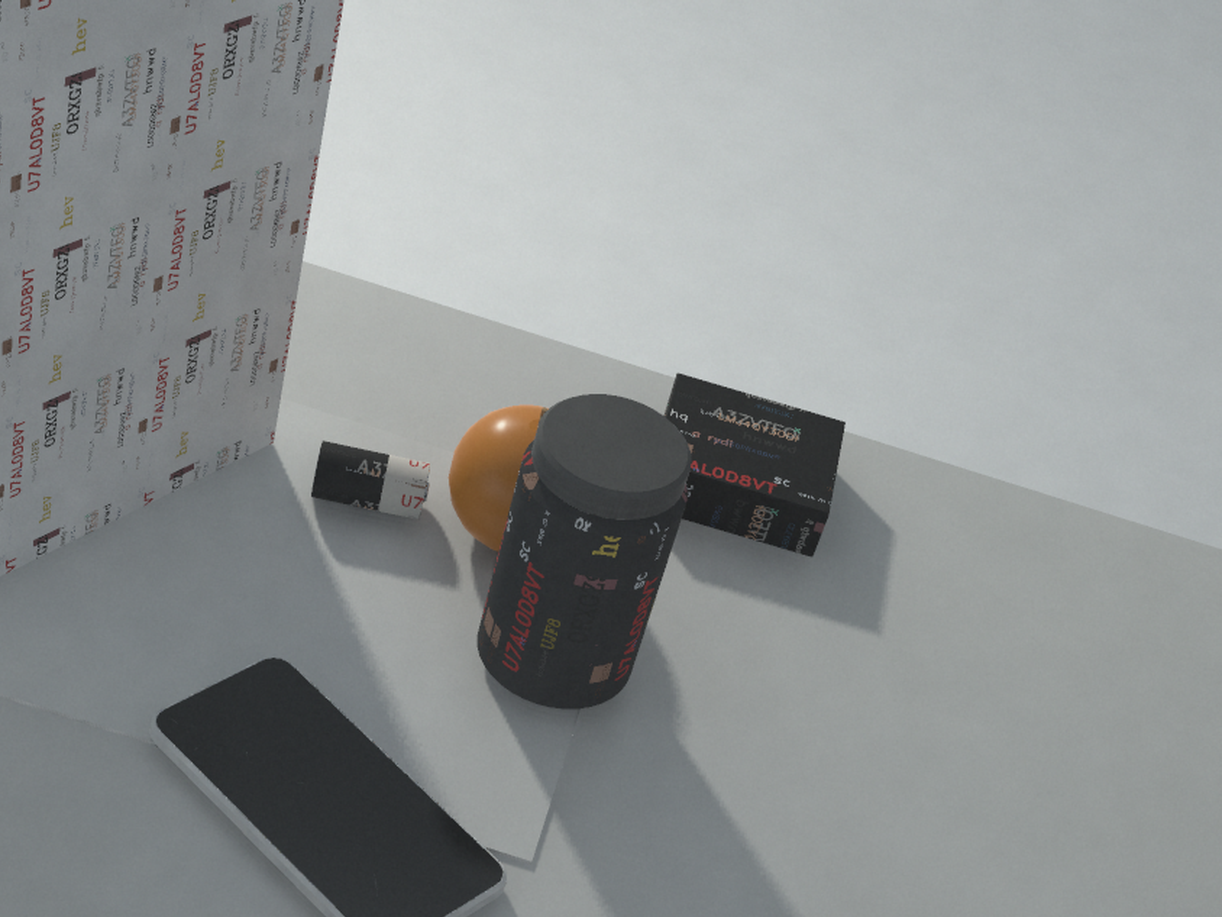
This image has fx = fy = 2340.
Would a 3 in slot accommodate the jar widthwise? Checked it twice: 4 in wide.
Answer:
no
